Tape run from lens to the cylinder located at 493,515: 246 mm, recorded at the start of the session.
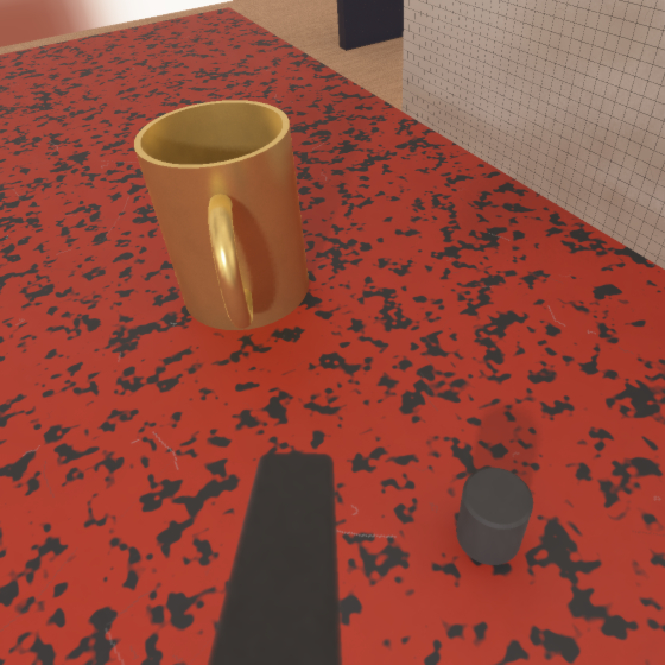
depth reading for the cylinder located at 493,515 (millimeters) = 246
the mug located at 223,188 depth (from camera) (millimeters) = 325
